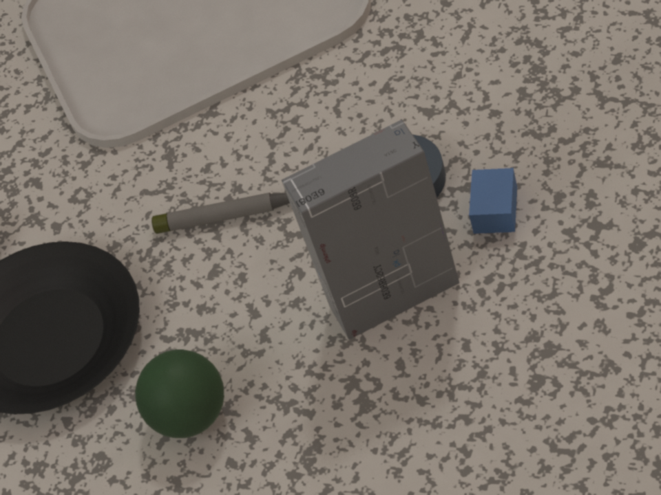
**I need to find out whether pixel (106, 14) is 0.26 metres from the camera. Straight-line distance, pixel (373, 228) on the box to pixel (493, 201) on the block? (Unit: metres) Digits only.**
0.14

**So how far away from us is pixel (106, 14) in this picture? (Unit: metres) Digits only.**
1.63

